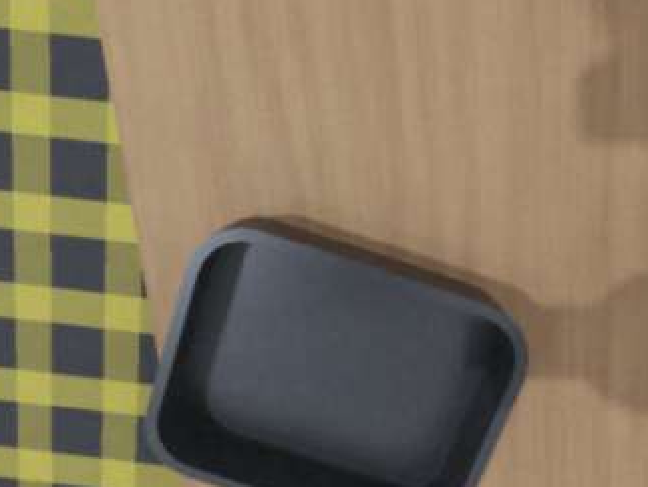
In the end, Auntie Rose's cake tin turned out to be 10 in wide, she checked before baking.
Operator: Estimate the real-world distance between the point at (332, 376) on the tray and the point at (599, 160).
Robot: 5.3 in
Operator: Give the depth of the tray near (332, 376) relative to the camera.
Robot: 10.2 in
